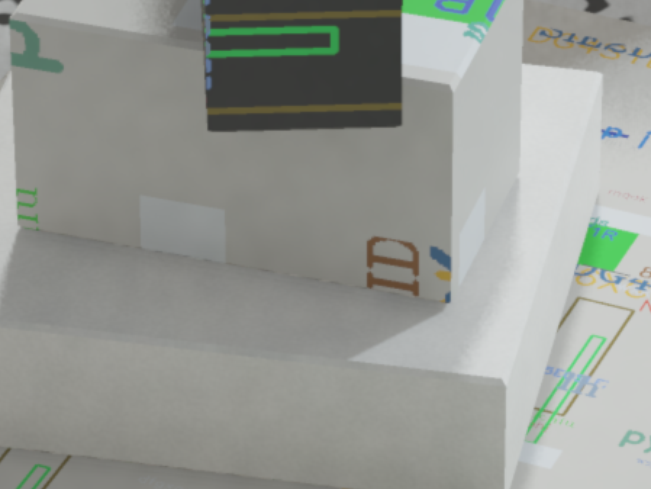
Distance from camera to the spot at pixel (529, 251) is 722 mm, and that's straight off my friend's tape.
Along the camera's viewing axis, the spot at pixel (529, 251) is 722 mm out.
